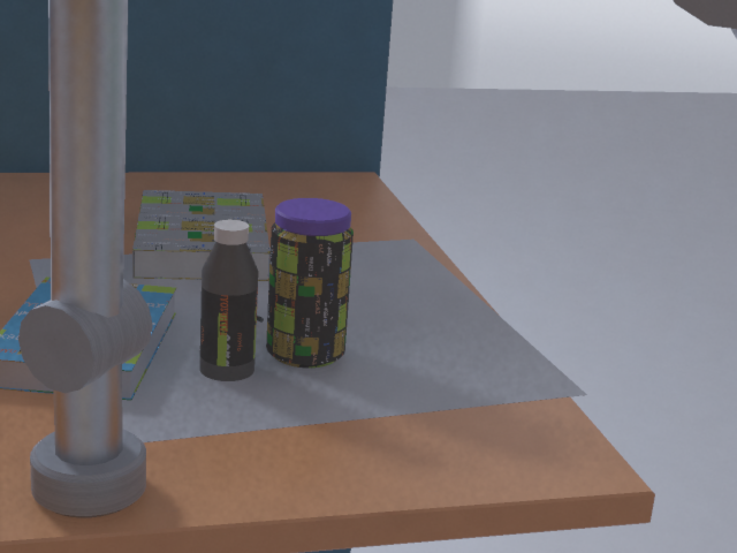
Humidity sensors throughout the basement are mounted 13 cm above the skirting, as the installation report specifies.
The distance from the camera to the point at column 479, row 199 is 420 cm.
